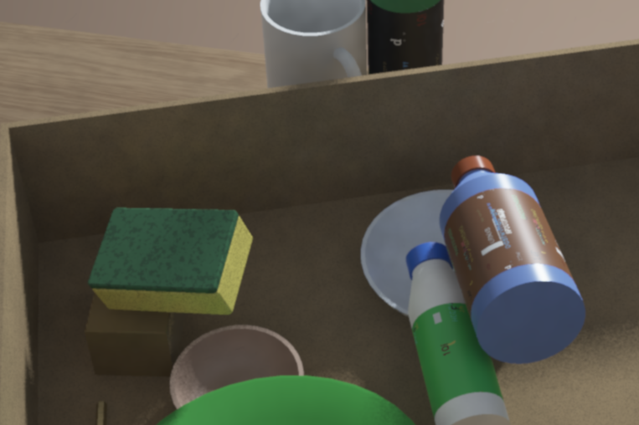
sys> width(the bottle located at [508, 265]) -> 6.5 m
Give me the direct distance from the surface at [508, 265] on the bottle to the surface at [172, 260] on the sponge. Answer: approx. 21.3 centimeters
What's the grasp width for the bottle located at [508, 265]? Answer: Roughly 6.5 centimeters. The 6.5 m figure must have the wrong number or unit.
